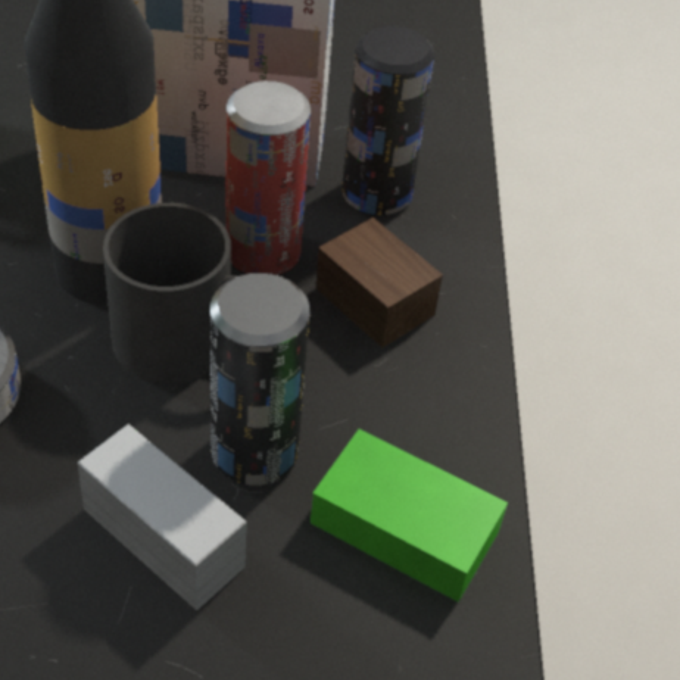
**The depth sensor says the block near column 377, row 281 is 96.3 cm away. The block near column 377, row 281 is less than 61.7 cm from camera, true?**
No.

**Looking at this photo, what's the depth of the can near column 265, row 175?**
It's 93.4 cm away.

